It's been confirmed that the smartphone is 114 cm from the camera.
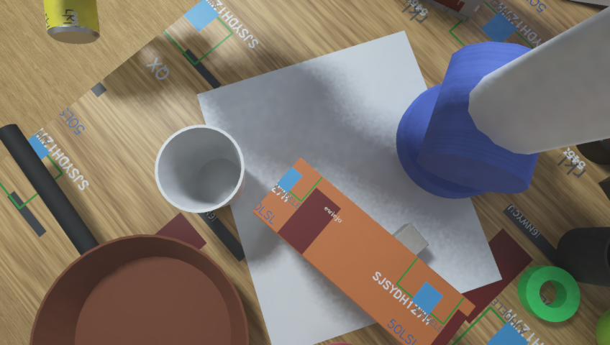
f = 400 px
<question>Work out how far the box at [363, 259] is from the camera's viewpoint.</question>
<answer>34 cm</answer>
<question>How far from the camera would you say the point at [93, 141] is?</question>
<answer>52.1 cm</answer>
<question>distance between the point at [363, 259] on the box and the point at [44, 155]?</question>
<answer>43.5 cm</answer>
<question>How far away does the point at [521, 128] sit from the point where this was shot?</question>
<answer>32.2 cm</answer>
